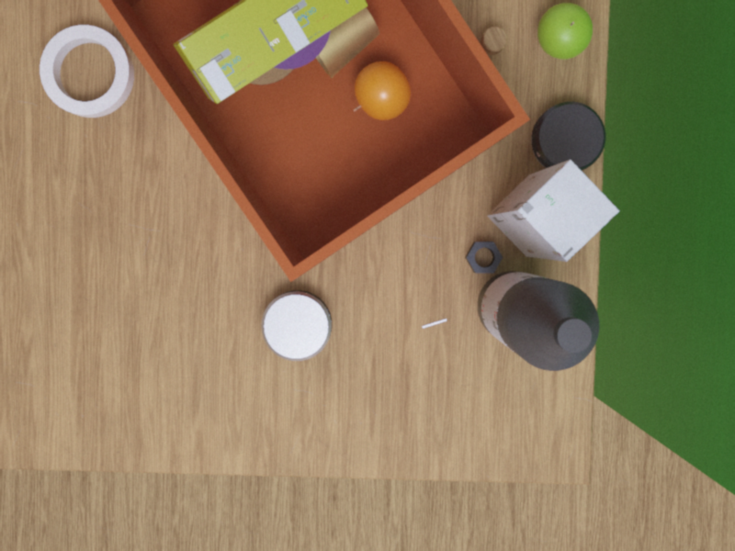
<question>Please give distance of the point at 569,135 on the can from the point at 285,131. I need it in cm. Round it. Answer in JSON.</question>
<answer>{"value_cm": 34}</answer>
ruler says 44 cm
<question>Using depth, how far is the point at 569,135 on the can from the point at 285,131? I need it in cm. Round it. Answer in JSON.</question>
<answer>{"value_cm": 44}</answer>
